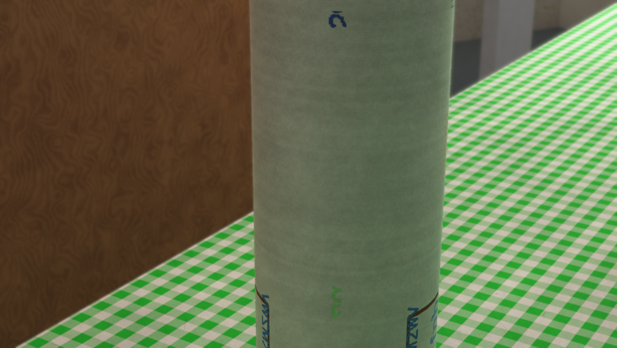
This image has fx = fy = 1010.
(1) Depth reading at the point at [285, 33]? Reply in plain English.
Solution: The range from the camera to the point at [285, 33] is 0.245 m.
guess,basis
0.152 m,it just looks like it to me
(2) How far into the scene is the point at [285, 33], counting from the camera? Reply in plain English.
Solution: Measured from the camera, the point at [285, 33] is 0.245 m away.
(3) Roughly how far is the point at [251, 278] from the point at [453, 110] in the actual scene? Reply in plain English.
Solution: The Euclidean distance from the point at [251, 278] to the point at [453, 110] measures 0.224 m.
